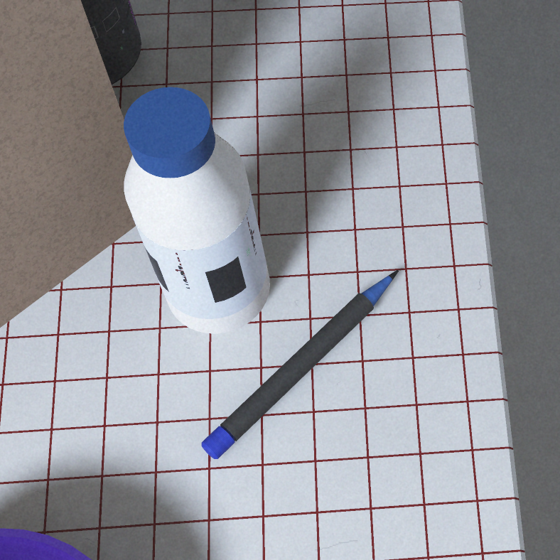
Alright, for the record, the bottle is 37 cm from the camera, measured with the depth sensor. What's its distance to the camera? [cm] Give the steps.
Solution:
Depth = 37.0 cm (given)
No estimate is needed, so the answer is 37.0 cm.
